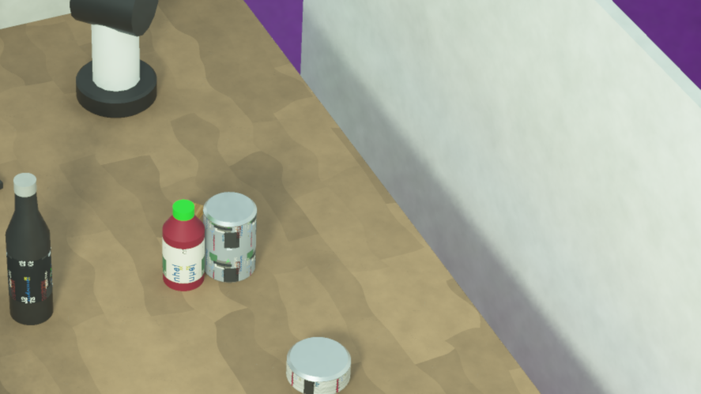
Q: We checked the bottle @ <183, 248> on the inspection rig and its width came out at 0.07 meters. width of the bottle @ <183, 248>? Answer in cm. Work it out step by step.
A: True span = 7.0 cm (given)
Answer: 7.0 cm
